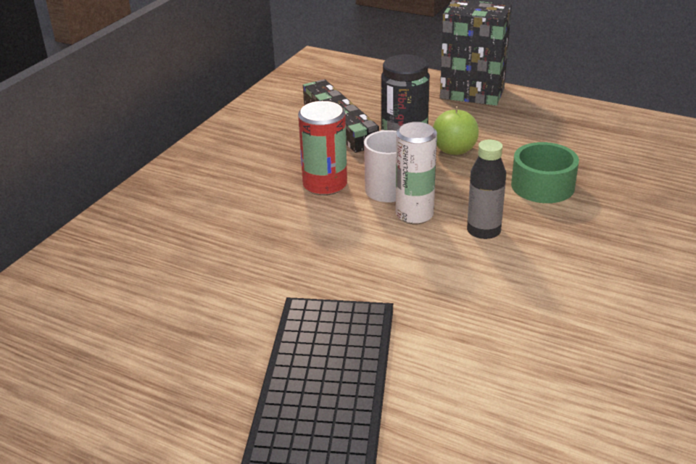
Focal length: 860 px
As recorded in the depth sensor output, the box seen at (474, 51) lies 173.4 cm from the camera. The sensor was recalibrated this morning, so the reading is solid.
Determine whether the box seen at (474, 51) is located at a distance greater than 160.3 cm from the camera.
yep
